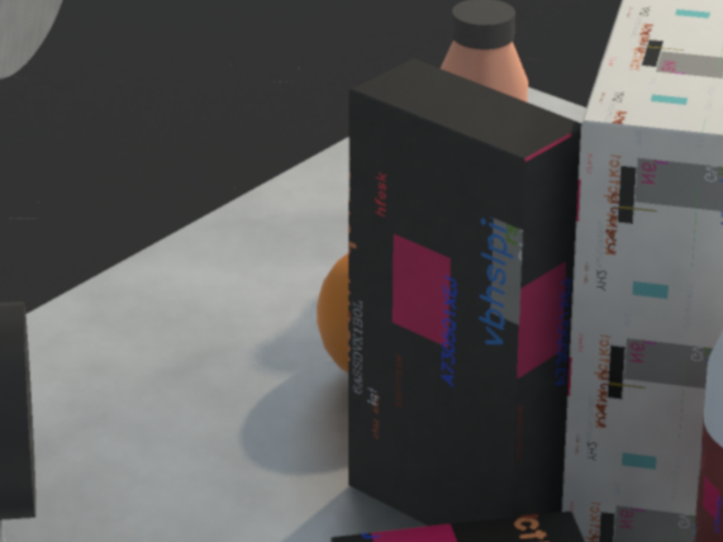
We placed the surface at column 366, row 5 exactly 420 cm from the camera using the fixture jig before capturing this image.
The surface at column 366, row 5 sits 420 cm from the camera.
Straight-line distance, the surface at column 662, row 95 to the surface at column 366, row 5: 281 cm.
